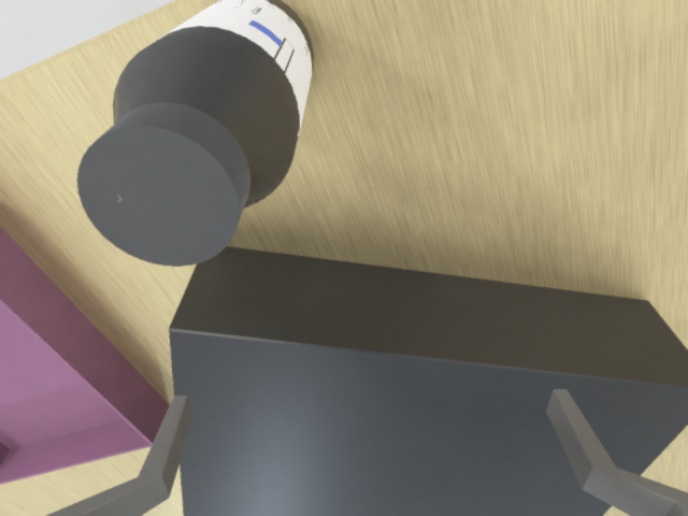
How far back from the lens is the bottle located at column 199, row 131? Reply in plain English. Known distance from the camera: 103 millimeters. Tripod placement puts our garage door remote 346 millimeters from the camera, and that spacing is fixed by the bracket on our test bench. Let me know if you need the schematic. The camera is 103 millimeters from the bottle located at column 199, row 131.
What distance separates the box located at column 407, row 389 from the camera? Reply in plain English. That's 247 millimeters.
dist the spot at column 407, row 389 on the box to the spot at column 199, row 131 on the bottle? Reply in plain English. It comes to 184 millimeters.
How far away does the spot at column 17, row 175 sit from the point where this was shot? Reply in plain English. The camera is 258 millimeters from the spot at column 17, row 175.
